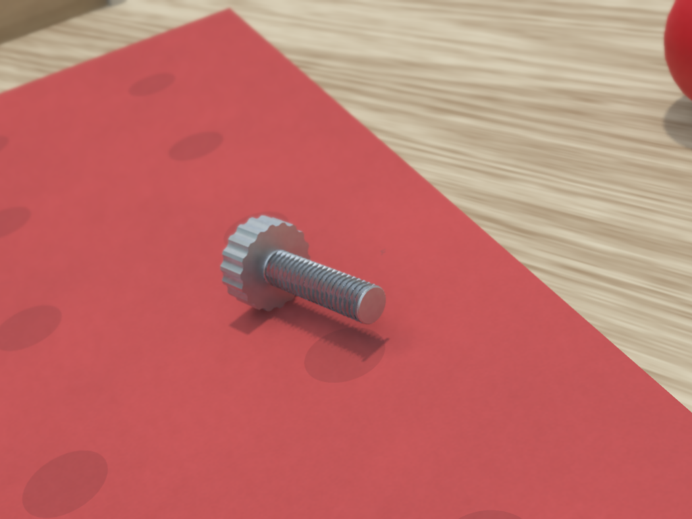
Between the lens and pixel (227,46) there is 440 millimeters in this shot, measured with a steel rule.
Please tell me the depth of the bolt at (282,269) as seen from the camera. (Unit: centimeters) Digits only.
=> 25.9
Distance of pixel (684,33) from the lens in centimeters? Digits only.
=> 27.9
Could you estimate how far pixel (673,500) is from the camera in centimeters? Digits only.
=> 19.1
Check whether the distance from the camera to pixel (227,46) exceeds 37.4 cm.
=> Yes.
